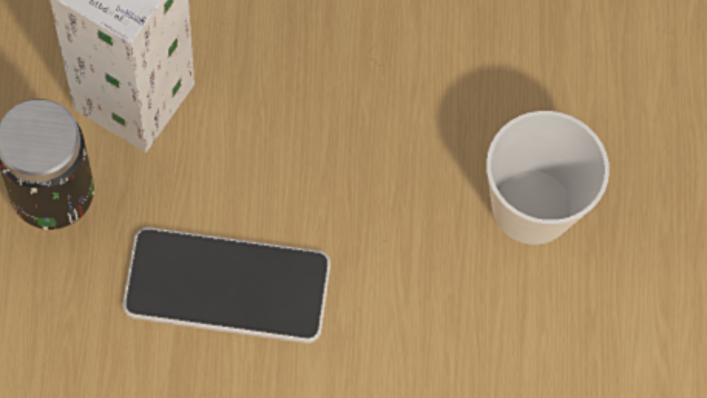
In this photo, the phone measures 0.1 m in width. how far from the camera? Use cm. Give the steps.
Actual size ~ 10.0 cm (as stated)
Edges: (220, 331), (233, 239)
Size in pixels = sqrt((233 - 220)**2 + (331 - 239)**2) = 93 px
Focal length ~ 1920 px
Depth = focal length * actual size / size in pixels = 1920 * 10.0 / 93 = 206.5 cm
